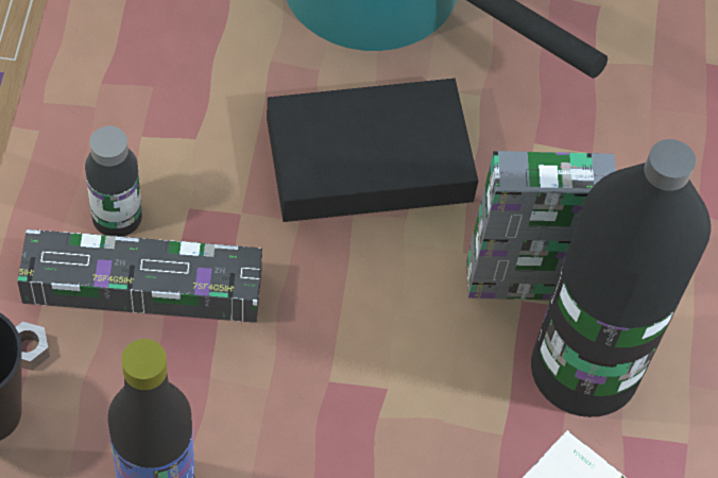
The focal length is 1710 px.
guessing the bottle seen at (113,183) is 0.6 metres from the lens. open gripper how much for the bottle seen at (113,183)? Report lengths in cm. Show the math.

Distance ≈ 138.4 cm
Edges: (88, 184), (138, 178)
Span in the image = sqrt((138 - 88)^2 + (184 - 178)^2) = 50 px
True span = distance * span in the image / focal length = 138.4 * 50 / 1710 = 4.0 cm
